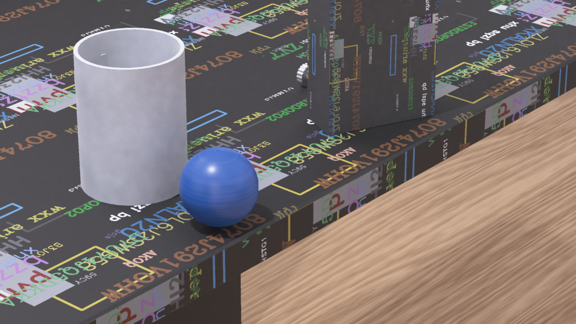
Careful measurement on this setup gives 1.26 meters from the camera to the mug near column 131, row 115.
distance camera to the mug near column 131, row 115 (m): 1.26
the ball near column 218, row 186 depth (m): 1.23
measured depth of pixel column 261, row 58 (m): 1.55
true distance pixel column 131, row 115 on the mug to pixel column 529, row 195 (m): 1.76
